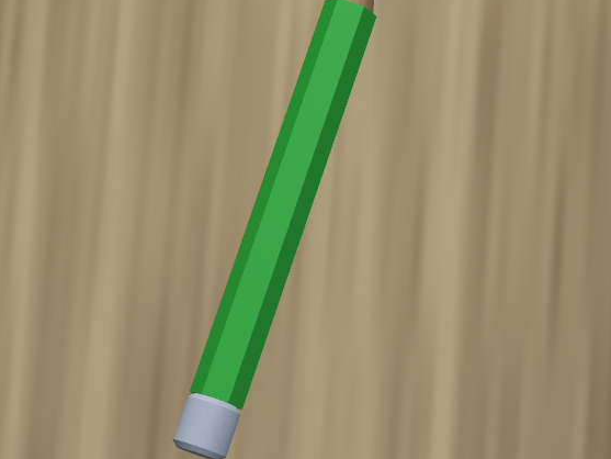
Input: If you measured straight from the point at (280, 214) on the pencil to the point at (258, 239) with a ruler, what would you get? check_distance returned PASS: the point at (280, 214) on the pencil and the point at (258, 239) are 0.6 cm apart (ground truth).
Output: 0.6 cm
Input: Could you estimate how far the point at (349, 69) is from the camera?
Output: About 45.7 cm
